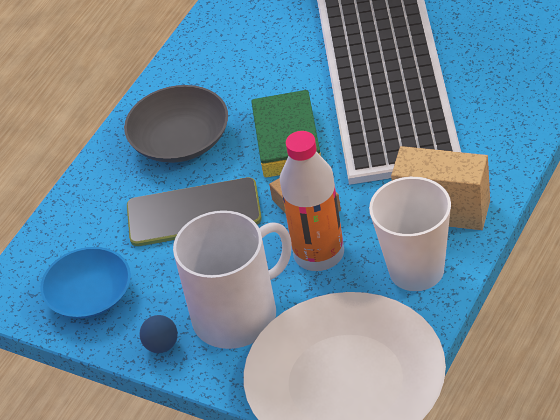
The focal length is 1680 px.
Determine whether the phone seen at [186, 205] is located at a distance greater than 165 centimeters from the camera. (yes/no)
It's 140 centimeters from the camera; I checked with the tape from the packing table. No
